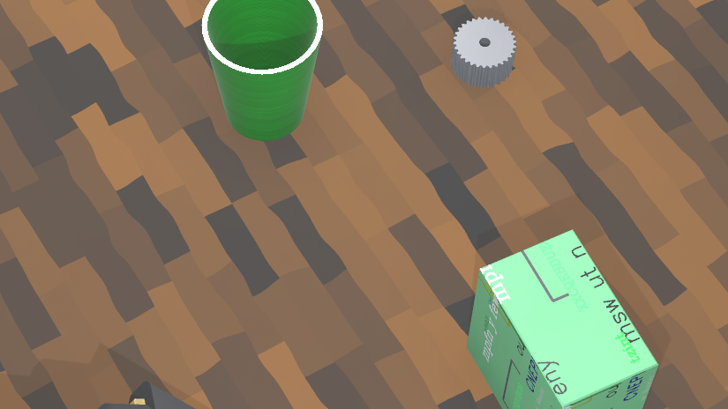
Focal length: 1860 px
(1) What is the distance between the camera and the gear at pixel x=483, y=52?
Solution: 44.6 inches.
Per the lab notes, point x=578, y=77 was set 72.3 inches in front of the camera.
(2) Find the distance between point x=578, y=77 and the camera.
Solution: 72.3 inches.
